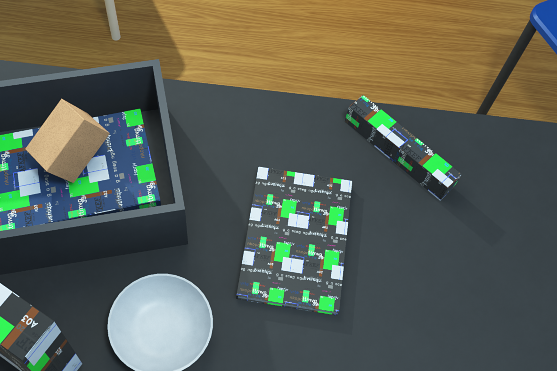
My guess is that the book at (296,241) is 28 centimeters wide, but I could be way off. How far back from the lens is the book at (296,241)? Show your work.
Real size ≈ 14.7 cm
Edge pixels: (247, 232), (345, 248)
Apparent size = √((345 - 247)² + (248 - 232)²) = 99 px
Focal length ≈ 720 px
Distance = focal length × real size / apparent size = 720 × 14.7 / 99 = 106.9 cm
